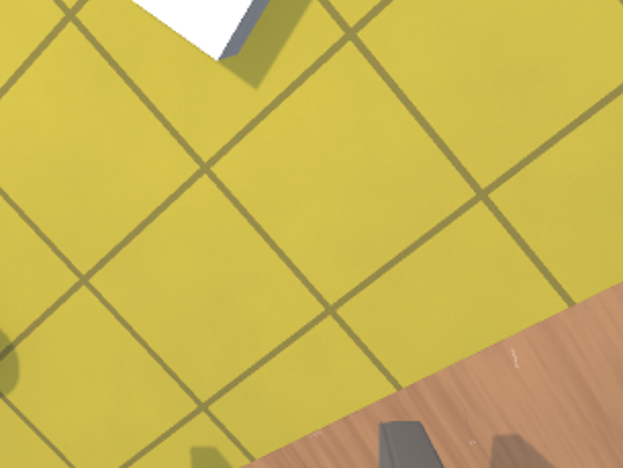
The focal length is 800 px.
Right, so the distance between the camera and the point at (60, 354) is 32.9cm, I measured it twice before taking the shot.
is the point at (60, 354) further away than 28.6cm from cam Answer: Yes
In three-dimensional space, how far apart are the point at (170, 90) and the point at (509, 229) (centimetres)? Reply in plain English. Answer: I get 12.9cm.
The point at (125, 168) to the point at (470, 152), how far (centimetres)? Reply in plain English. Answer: Straight line: 12.5cm.
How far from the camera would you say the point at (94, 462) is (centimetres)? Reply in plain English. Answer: That's 34.2cm.
